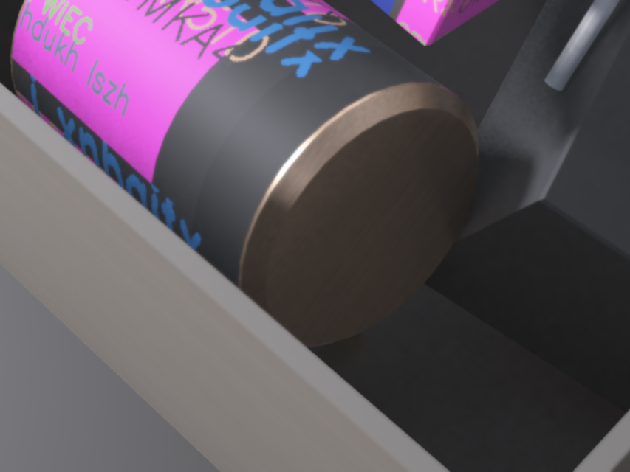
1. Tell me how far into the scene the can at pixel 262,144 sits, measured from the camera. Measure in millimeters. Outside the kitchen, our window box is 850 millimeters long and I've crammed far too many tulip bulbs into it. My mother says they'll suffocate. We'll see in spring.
roughly 344 millimeters
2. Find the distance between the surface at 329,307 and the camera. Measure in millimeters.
roughly 371 millimeters
